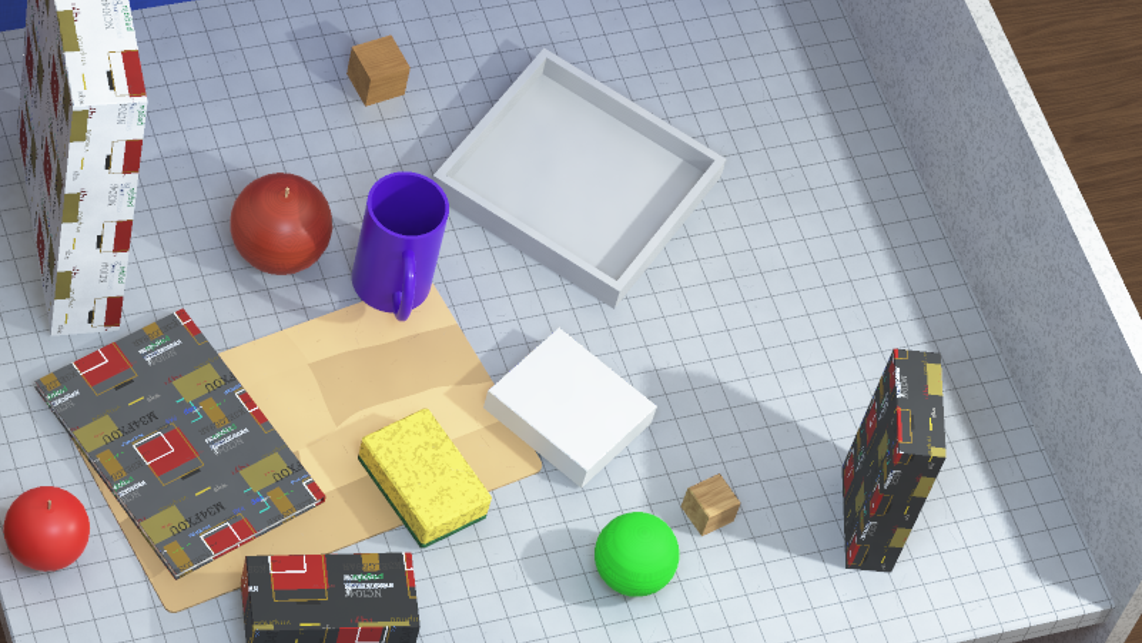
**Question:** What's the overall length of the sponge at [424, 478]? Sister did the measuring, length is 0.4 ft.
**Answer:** 0.4 ft

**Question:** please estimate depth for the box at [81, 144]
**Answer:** ~11.2 ft

